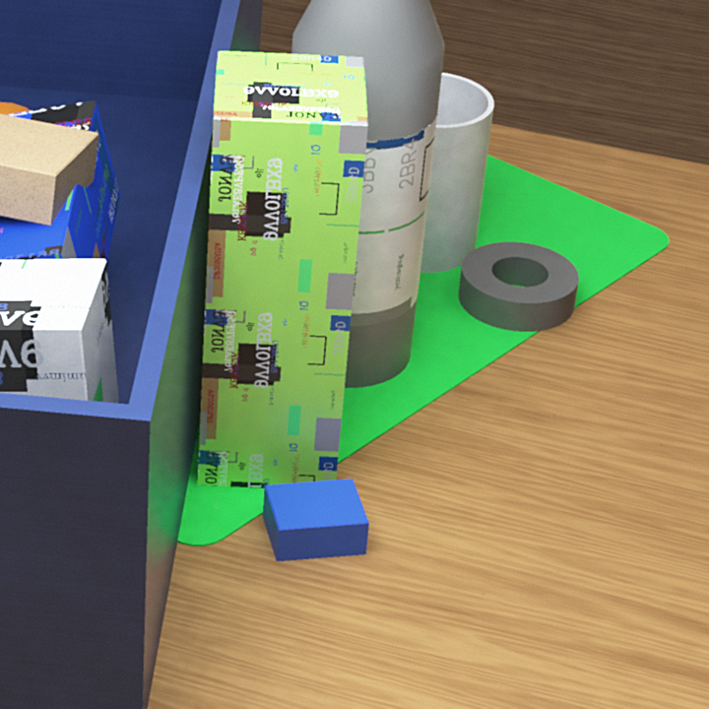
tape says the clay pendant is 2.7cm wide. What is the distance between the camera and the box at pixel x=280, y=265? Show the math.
Real span ≈ 6.8 cm
Edge pixels: (206, 268), (353, 274)
Span in pixels = √((353 - 206)² + (274 - 268)²) = 147 px
Focal length ≈ 2110 px
Depth = focal length · real span / span in pixels = 2110 · 6.8 / 147 = 97.6 cm
